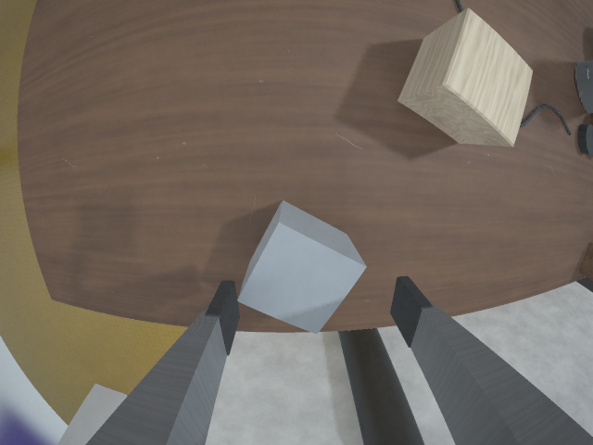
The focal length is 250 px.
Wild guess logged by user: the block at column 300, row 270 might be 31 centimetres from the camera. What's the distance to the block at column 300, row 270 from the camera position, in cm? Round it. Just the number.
10
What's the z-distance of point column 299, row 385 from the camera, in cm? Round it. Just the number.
41
